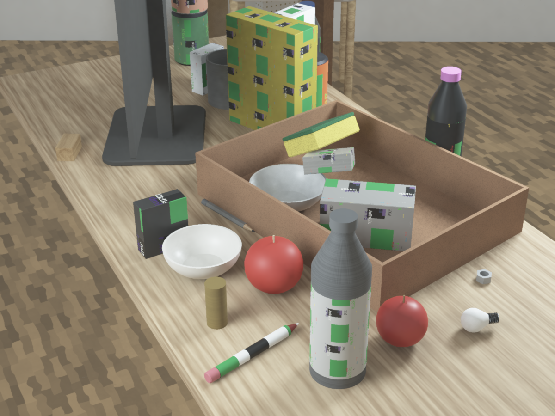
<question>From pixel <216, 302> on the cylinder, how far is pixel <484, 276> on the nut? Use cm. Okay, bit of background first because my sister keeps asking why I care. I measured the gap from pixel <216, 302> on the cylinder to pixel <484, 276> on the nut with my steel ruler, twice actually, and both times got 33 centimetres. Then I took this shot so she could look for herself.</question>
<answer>33 centimetres</answer>
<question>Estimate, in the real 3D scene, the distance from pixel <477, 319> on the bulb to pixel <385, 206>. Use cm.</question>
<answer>19.5 centimetres</answer>
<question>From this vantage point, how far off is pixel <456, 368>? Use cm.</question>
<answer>95 centimetres</answer>
